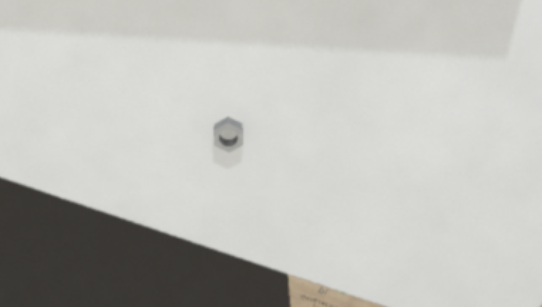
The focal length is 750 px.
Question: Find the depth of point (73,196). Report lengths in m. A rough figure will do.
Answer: 0.35 m

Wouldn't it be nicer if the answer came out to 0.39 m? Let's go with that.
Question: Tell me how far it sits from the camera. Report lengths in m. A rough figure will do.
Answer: 0.35 m

